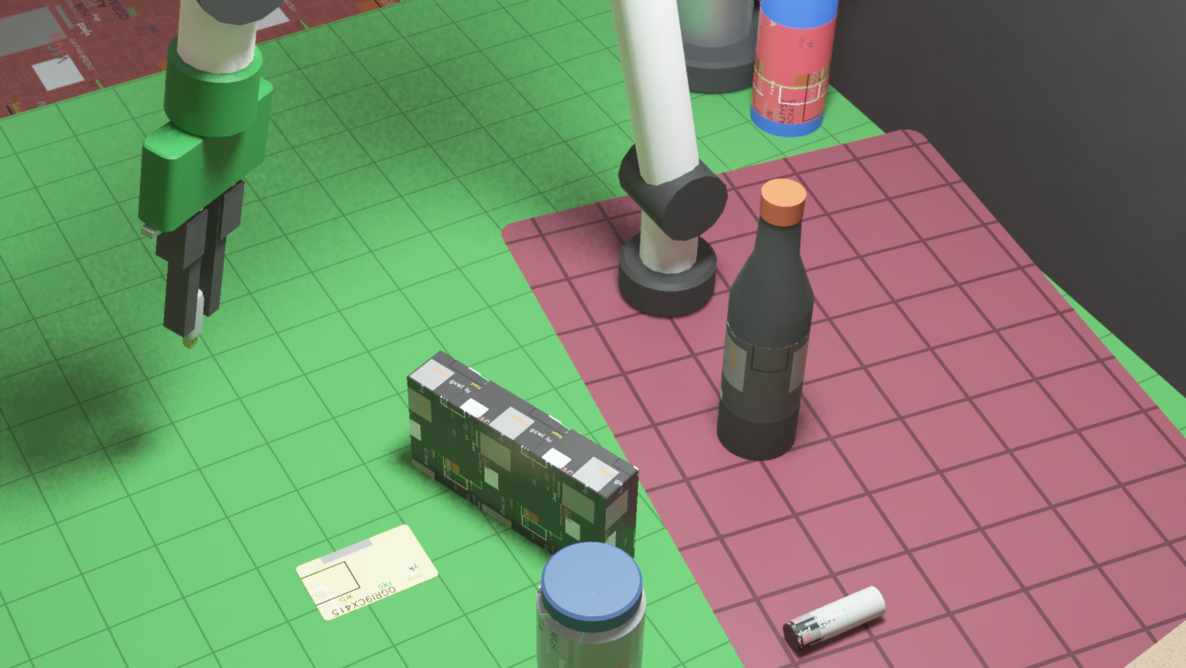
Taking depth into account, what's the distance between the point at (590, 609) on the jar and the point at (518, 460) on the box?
Roughly 7.9 in.
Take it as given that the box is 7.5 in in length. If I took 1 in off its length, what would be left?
6.5 in.
